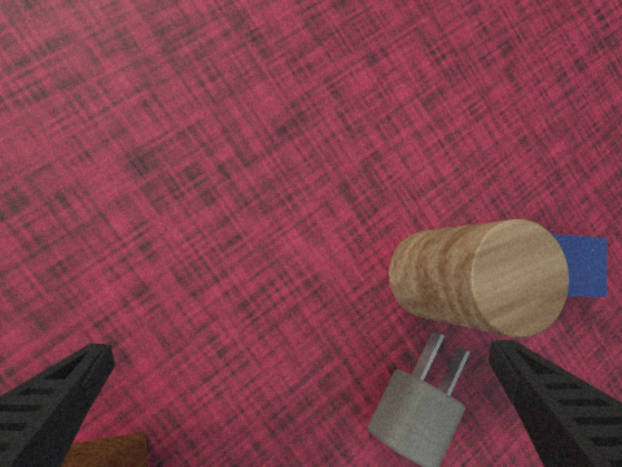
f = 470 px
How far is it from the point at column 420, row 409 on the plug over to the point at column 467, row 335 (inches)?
1.9 inches

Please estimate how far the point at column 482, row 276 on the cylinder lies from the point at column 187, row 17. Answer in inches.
5.3 inches

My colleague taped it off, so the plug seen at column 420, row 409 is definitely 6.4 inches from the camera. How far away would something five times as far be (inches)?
32 inches

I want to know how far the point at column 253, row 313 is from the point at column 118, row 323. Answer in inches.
1.8 inches

